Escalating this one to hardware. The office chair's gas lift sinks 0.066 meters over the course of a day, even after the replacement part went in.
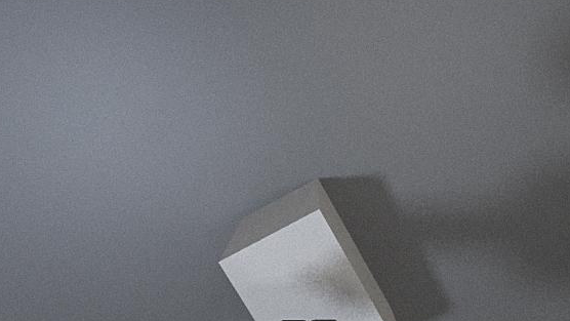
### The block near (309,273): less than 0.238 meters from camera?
yes

